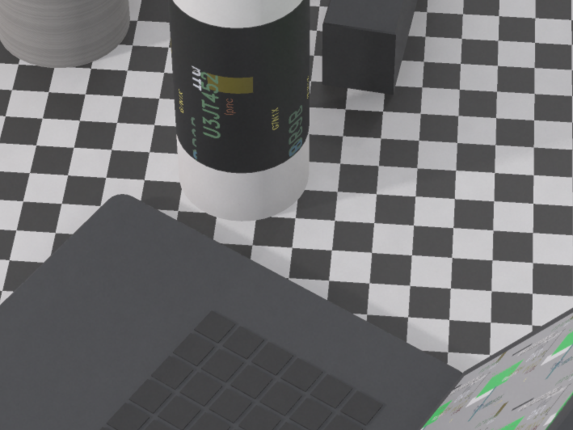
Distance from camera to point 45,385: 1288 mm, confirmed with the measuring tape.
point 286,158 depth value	1368 mm
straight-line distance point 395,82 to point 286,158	146 mm
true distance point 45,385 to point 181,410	87 mm
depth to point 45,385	1288 mm
